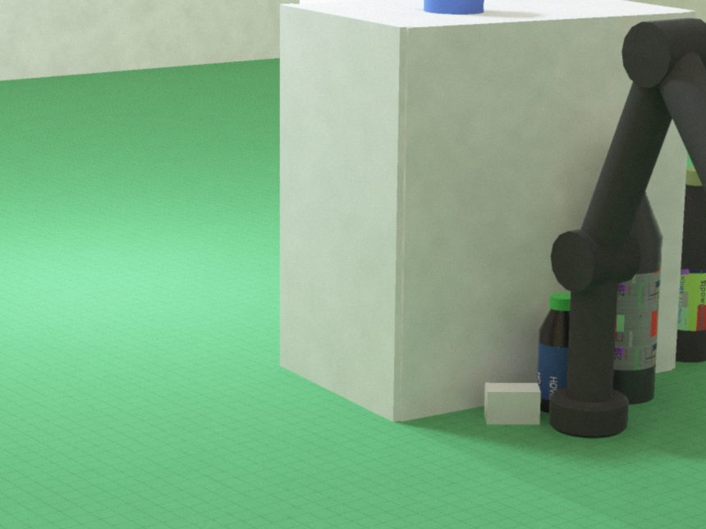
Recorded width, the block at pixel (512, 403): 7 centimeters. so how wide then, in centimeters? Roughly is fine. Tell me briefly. 7 centimeters wide.
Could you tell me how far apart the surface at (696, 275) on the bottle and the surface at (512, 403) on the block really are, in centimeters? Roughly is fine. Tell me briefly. Straight line: 41 centimeters.
